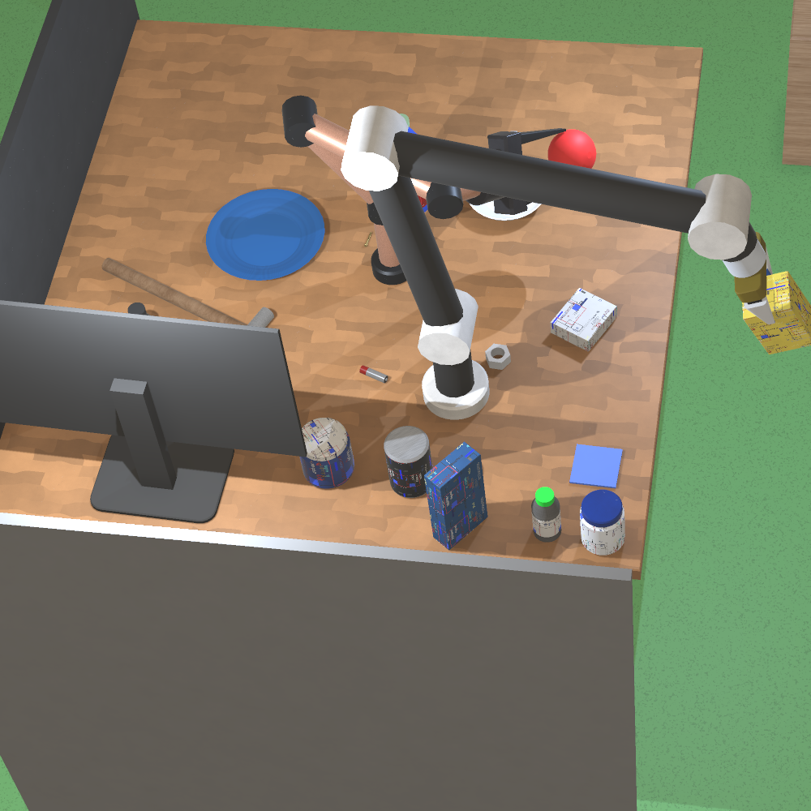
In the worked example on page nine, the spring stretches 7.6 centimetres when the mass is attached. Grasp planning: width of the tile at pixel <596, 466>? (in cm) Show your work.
Distance from the camera ≈ 368.2 cm
Edge pixels: (573, 463), (619, 468)
Apparent span = sqrt((619 - 573)^2 + (468 - 463)^2) = 46 px
Focal length ≈ 2220 px
Physical span = distance from the camera * apparent span / focal length = 368.2 * 46 / 2220 = 7.6 cm
